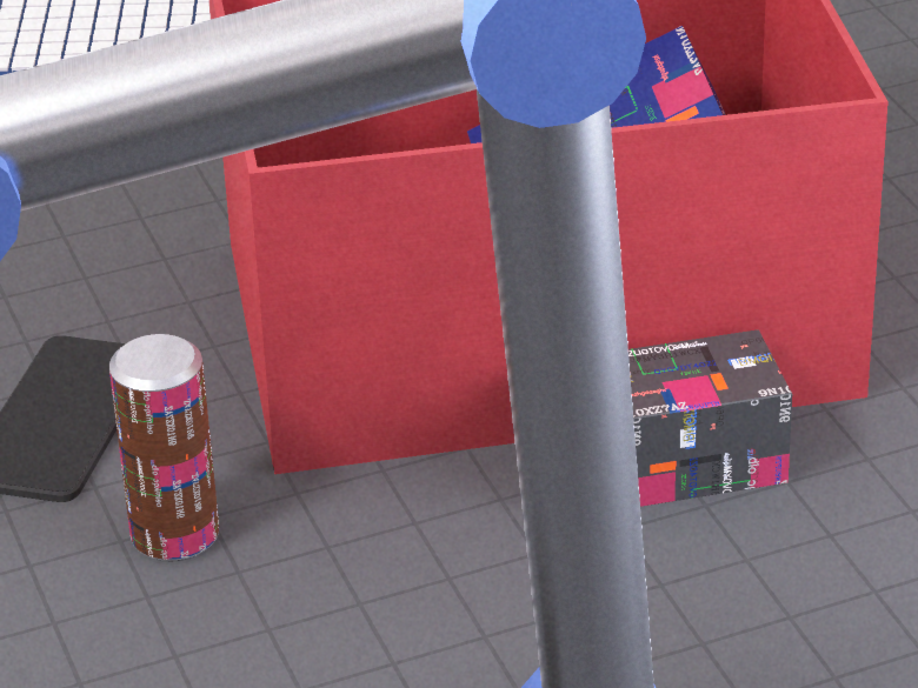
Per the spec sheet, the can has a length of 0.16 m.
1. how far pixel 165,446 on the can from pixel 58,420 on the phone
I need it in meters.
0.21 m.
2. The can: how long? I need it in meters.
0.16 m.
